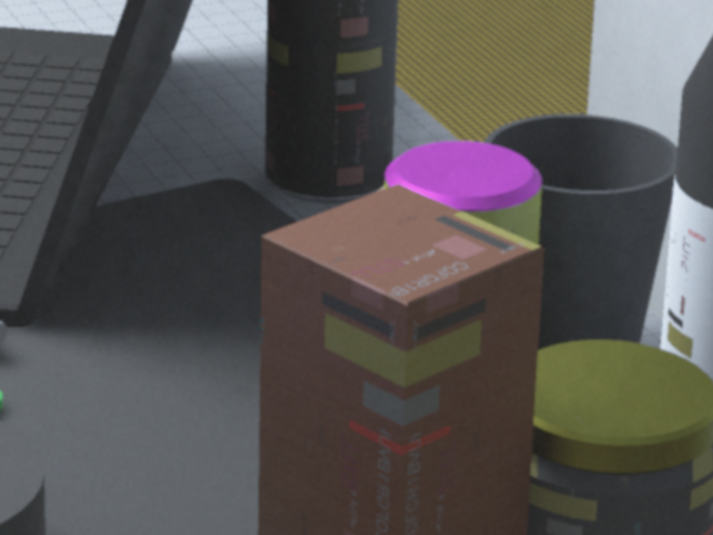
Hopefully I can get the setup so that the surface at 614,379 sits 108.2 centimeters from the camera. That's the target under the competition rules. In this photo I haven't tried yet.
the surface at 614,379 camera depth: 108.3 centimeters
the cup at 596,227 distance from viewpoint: 128.8 centimeters
